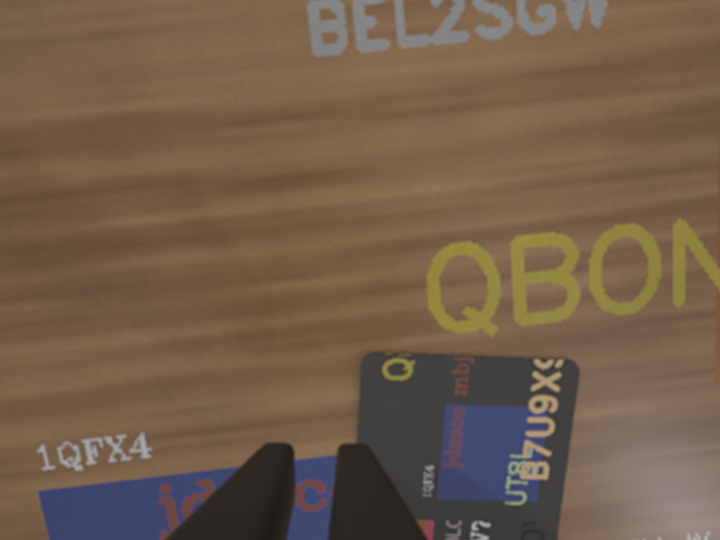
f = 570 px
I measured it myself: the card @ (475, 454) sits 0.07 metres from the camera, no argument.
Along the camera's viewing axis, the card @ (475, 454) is 0.07 metres out.
